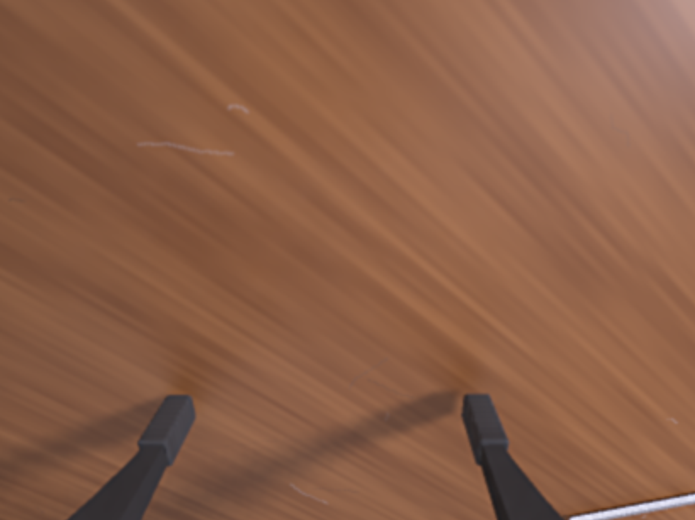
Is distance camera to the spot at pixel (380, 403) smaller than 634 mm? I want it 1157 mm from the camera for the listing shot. Yes.
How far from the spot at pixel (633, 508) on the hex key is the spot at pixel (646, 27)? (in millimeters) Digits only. 151
